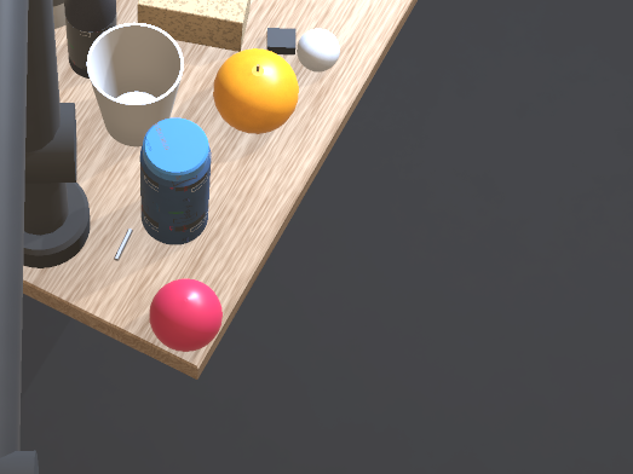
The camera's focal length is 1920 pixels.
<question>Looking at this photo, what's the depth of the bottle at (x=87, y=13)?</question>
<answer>about 1.8 m</answer>
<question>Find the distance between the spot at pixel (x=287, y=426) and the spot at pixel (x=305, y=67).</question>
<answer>about 0.82 m</answer>
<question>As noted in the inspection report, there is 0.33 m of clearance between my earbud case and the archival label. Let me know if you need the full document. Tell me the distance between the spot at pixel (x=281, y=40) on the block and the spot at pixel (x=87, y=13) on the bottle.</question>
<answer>about 0.21 m</answer>
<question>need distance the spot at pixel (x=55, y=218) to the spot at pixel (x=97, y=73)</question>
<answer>about 0.15 m</answer>
